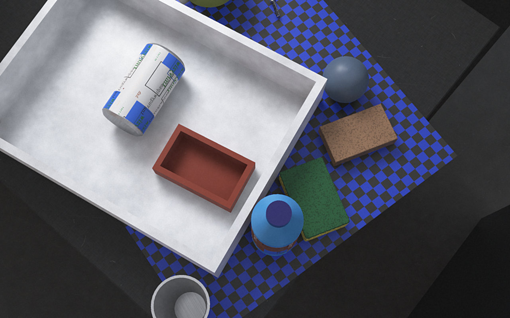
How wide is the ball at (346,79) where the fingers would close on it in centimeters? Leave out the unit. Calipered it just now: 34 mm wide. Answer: 3.4
